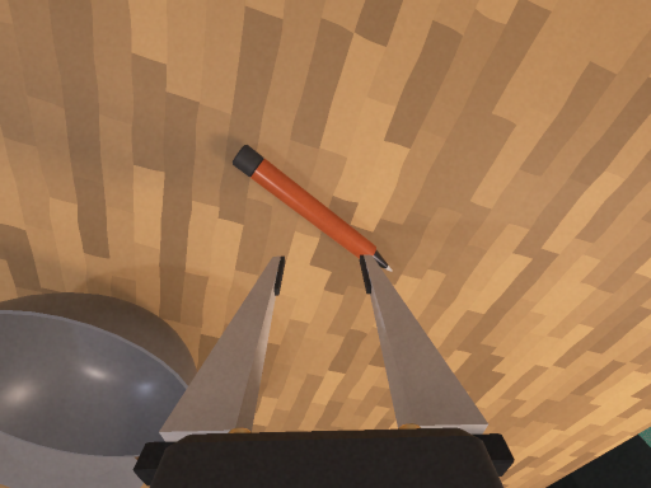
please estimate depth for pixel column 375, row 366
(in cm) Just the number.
26.8
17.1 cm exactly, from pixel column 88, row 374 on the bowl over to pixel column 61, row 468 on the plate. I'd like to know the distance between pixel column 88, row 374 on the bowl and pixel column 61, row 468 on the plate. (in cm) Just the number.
17.1
